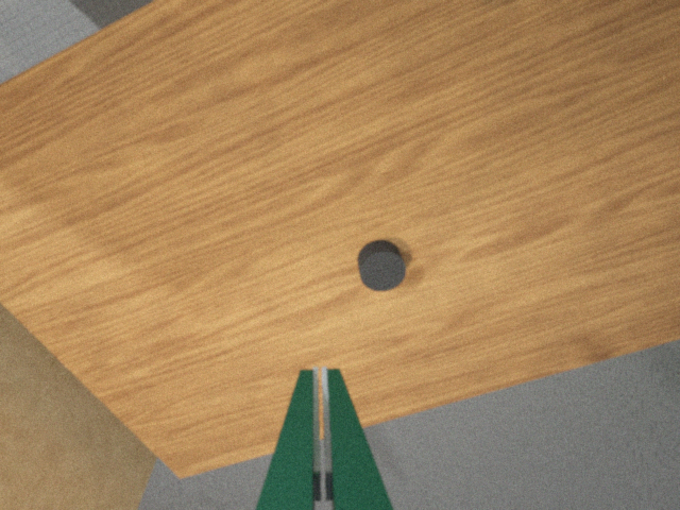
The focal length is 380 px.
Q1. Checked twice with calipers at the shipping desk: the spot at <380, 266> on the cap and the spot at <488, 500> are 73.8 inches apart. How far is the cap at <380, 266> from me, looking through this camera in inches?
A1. 15.8 inches

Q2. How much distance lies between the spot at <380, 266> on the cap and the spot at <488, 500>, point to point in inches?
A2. 73.8 inches

